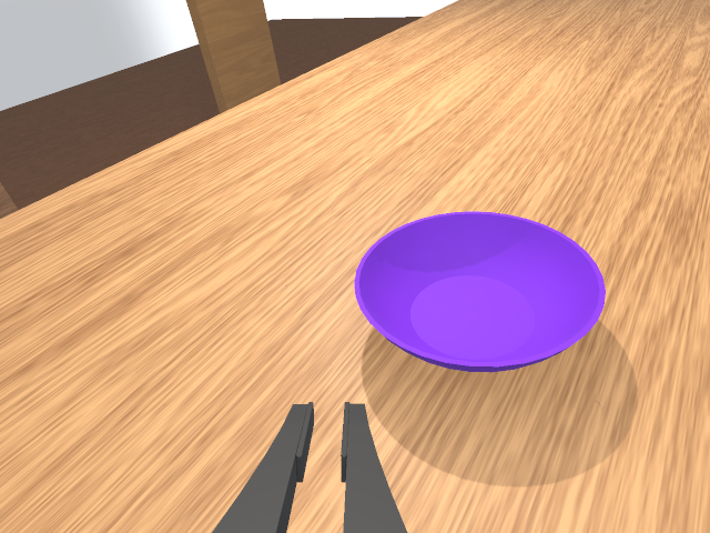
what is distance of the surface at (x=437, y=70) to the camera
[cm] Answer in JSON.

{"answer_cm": 74.9}

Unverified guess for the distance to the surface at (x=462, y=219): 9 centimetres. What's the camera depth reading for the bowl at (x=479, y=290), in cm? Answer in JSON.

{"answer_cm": 31.2}

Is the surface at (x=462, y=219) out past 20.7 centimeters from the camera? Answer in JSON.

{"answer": true}

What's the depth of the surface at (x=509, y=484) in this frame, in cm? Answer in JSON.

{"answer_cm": 21.2}

